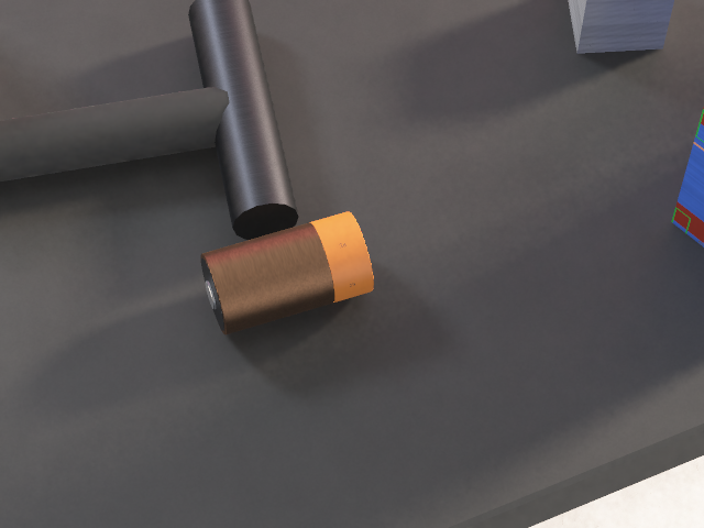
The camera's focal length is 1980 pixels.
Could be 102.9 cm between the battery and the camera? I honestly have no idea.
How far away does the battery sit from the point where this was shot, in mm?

761

